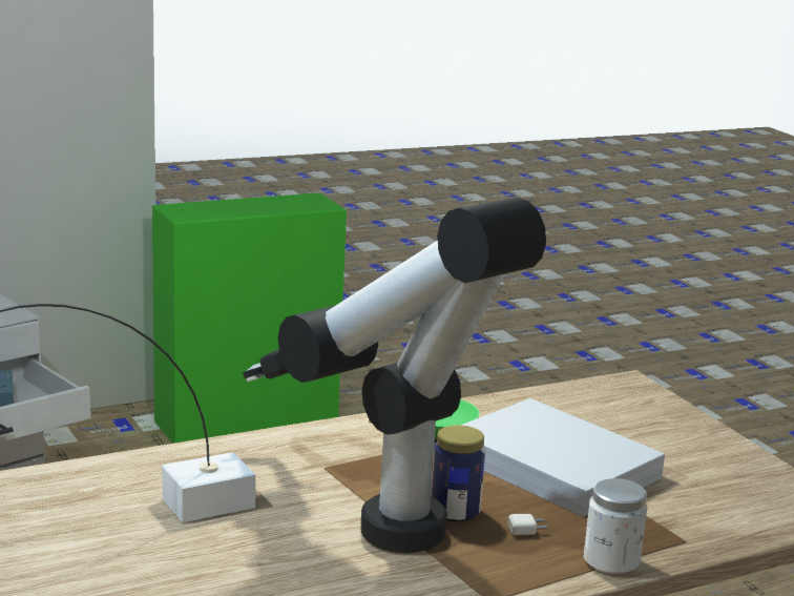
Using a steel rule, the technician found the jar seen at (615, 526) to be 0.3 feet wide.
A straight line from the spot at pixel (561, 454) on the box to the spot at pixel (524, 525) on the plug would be 0.8 feet long.
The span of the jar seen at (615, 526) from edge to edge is 0.3 feet.
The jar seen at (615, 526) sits 7.6 feet from the camera.
